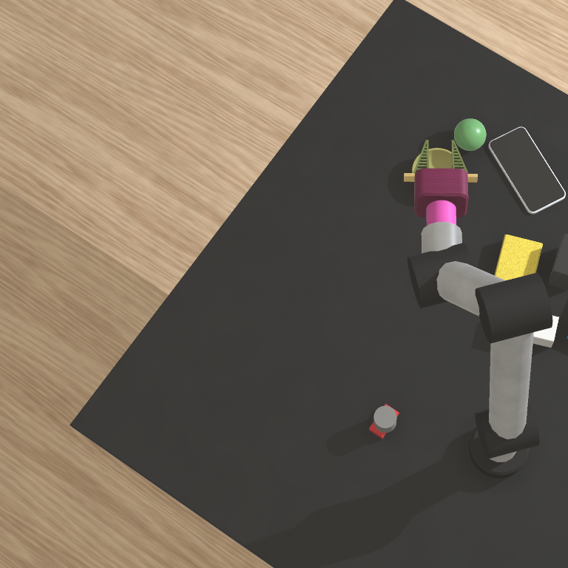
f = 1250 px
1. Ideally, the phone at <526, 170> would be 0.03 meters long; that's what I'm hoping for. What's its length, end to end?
It measures roughly 0.15 meters.
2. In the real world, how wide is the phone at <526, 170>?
Probably around 0.08 meters.
